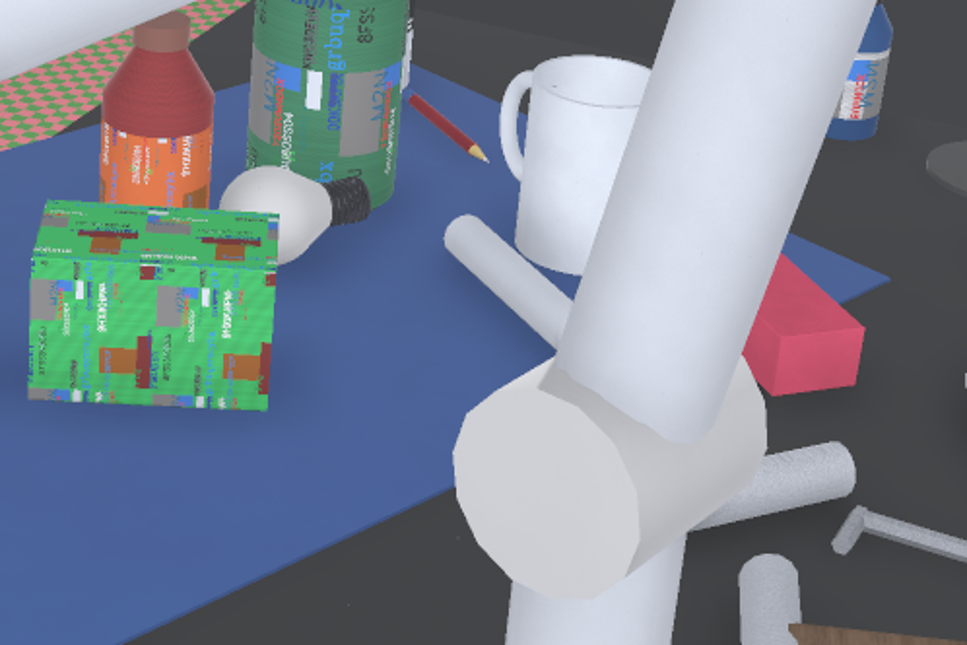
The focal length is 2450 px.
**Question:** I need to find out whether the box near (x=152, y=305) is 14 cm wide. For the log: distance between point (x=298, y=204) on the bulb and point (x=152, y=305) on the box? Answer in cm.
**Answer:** Around 16.6 cm.

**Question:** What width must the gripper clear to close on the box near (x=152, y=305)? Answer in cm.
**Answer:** Around 11.5 cm.

